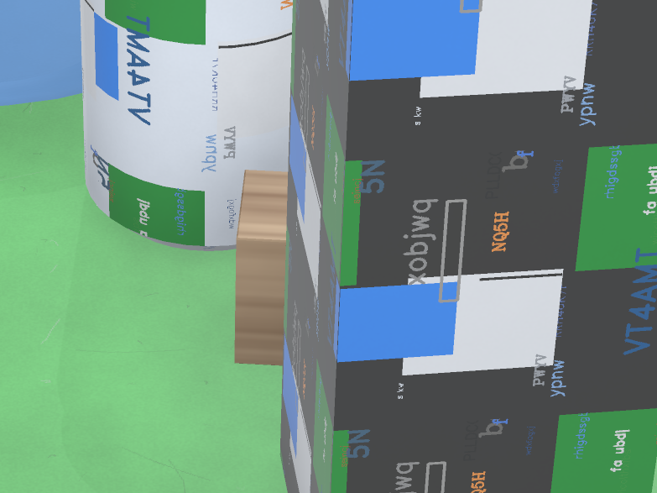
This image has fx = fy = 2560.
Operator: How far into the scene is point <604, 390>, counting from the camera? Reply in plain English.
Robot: The camera sees point <604, 390> at a depth of 51.6 cm.
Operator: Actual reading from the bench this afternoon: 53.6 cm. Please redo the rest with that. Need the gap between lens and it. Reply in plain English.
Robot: Along the camera's viewing axis, point <604, 390> is 53.6 cm out.
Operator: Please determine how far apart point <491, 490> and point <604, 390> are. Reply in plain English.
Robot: The direct distance between point <491, 490> and point <604, 390> works out to 3.4 cm.
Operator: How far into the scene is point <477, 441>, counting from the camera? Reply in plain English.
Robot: The camera depth at point <477, 441> is 53.9 cm.
